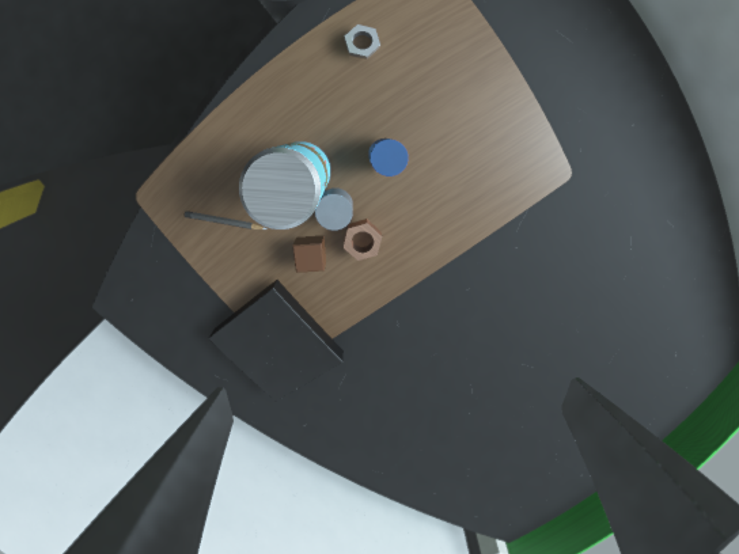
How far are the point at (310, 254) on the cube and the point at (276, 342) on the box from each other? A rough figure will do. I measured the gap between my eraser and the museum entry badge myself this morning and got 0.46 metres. 0.13 metres
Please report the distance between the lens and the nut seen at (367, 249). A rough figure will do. 0.4 metres, roughly.
